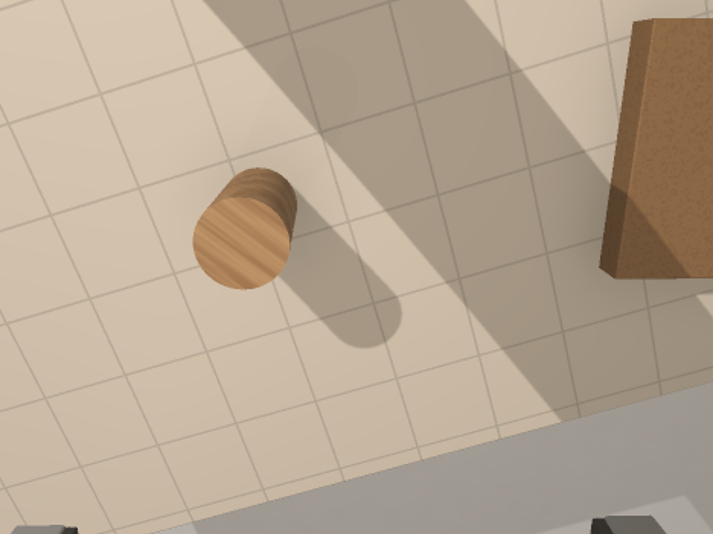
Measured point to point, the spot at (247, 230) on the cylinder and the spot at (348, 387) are 0.15 metres apart.
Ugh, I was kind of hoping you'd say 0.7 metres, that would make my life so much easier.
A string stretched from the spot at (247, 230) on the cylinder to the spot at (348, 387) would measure 0.15 metres.
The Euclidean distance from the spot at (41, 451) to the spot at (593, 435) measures 1.44 metres.
